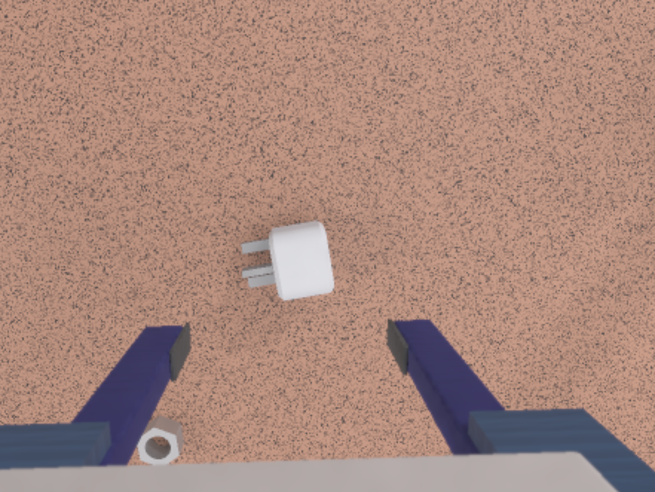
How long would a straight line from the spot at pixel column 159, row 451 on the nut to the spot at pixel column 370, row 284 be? 18cm
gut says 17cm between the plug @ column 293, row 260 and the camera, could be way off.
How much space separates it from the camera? 24.2cm
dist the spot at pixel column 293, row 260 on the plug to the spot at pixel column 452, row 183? 11.3cm
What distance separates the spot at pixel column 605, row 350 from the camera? 31cm
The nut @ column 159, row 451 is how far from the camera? 29cm
